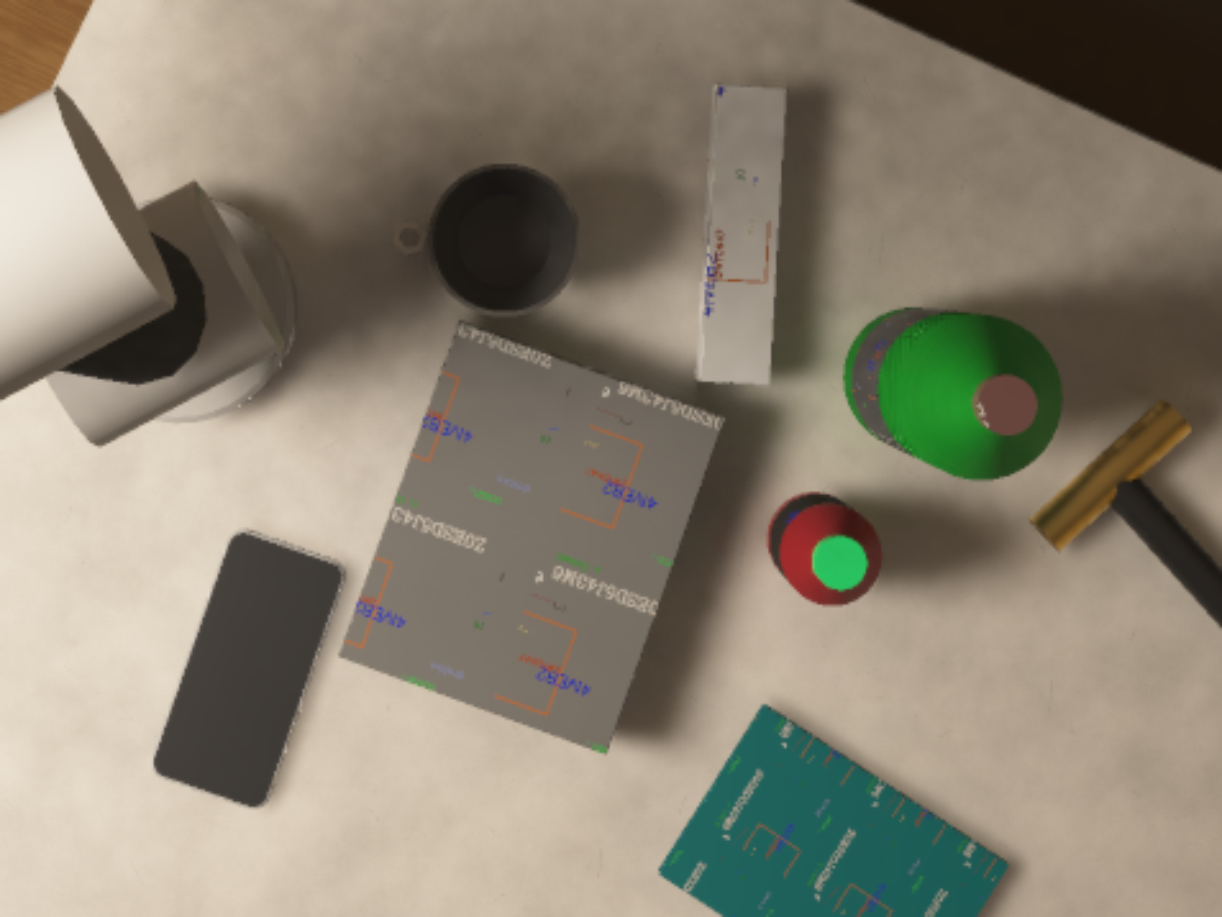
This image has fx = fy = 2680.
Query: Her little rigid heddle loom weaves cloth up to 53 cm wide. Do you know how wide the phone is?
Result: Roughly 7 cm.
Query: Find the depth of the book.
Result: About 163 cm from the camera.
